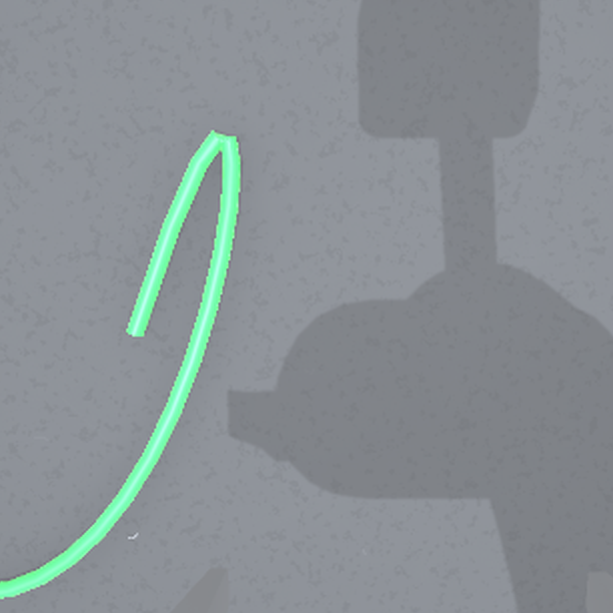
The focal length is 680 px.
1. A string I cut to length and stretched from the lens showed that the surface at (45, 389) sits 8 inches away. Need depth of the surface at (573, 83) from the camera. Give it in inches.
7
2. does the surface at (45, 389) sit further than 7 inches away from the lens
Yes.
